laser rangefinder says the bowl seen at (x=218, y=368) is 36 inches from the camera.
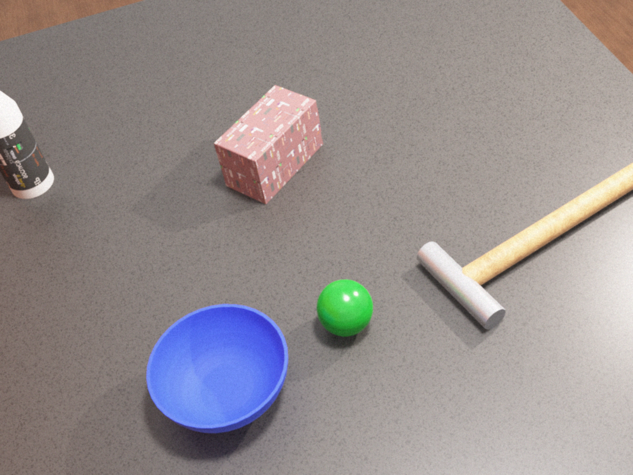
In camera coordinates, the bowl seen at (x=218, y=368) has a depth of 36 inches.
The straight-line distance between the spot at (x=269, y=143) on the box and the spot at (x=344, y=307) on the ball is 10.4 inches.
